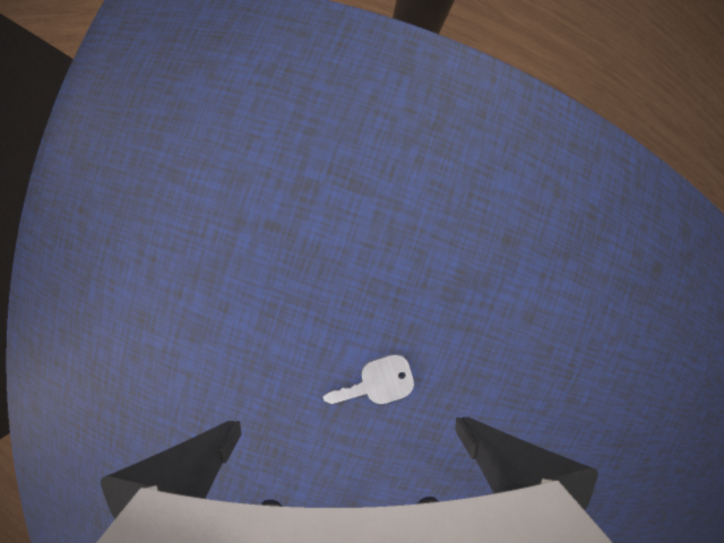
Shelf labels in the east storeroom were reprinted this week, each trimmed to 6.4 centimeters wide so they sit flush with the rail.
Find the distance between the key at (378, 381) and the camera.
17.7 centimeters.
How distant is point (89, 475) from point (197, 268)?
18.1 centimeters.
